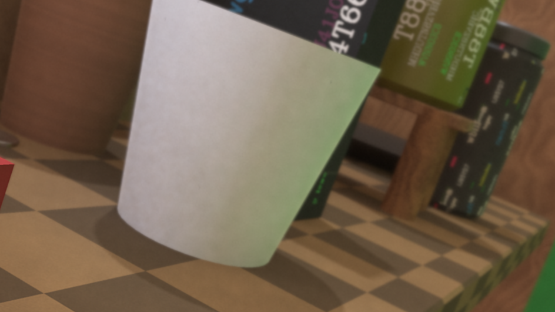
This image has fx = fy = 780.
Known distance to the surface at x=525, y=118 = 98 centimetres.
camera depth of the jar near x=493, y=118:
65 centimetres
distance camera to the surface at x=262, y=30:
28 centimetres
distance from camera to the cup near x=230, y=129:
29 centimetres
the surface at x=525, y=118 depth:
98 centimetres
